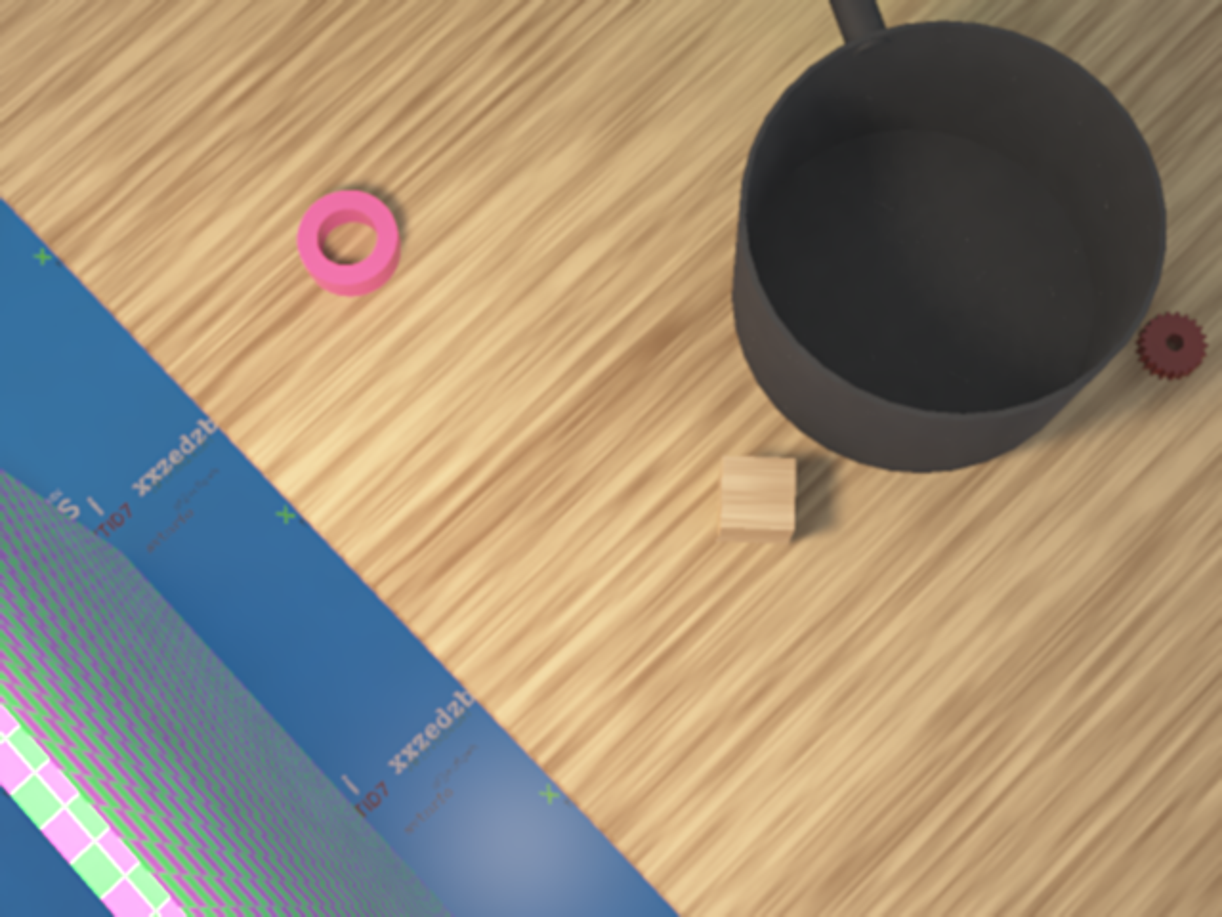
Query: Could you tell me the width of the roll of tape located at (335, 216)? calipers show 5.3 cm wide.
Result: 5.3 cm
